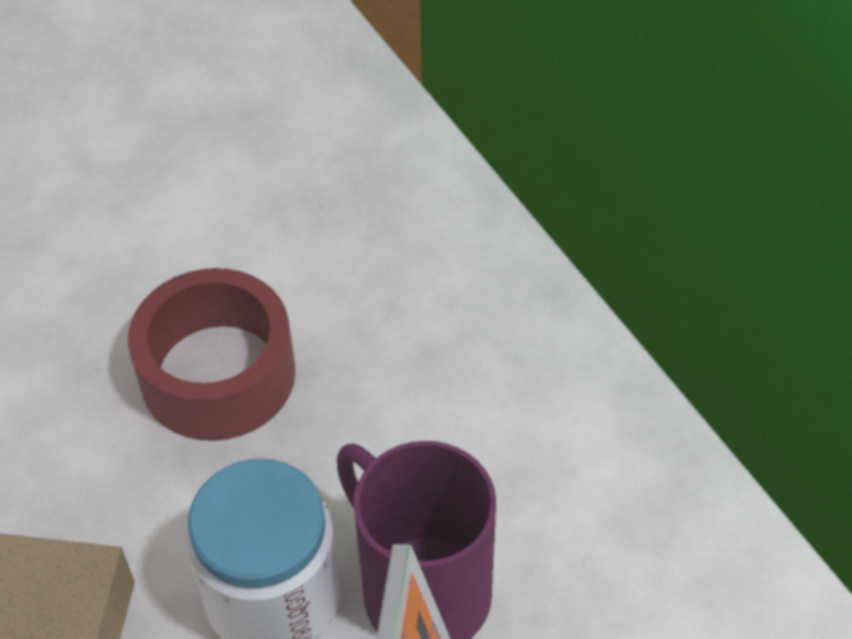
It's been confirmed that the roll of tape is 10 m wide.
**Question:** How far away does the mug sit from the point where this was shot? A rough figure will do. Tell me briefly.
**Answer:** It's about 89 cm away.

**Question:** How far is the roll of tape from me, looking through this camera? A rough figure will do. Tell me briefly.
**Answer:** 99 cm.

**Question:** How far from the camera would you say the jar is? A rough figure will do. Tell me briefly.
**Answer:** 80 cm from the camera.

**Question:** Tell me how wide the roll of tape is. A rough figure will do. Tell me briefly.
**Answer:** About 10 cm, going by the photo. Is 10 m a typo?

